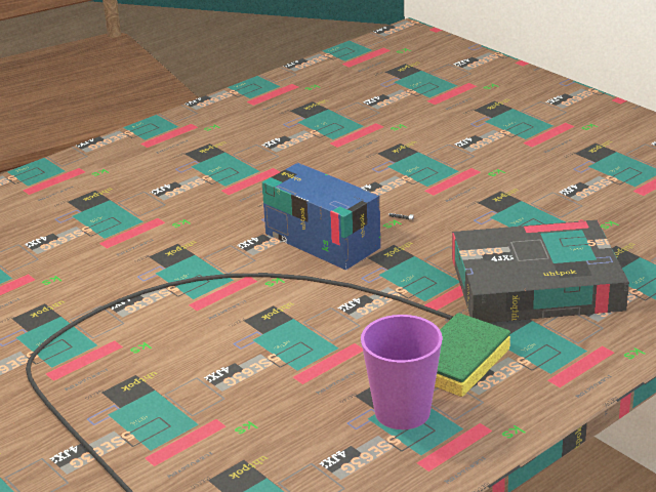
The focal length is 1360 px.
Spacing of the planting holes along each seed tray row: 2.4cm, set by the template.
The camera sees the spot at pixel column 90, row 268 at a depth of 166cm.
